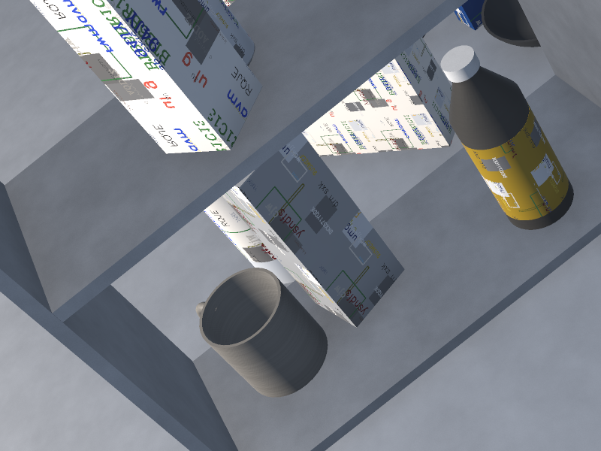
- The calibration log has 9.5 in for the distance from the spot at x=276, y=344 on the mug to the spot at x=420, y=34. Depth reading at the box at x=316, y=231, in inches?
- 28.1 in.
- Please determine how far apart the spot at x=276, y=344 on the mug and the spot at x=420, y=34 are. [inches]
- 9.5 in.
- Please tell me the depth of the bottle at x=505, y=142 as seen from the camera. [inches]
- 26.8 in.
